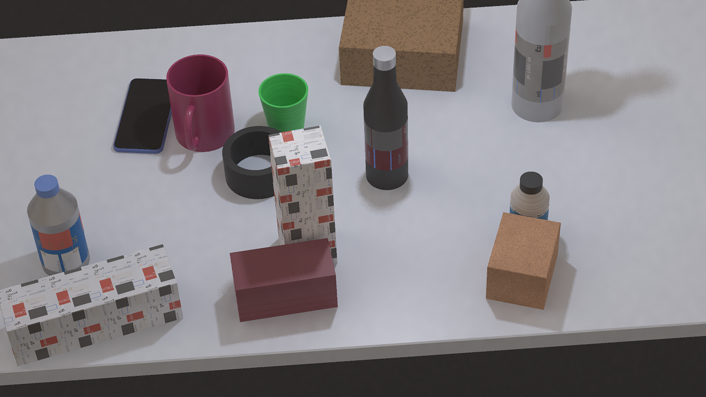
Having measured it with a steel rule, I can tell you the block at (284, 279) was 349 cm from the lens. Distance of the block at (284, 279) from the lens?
349 cm
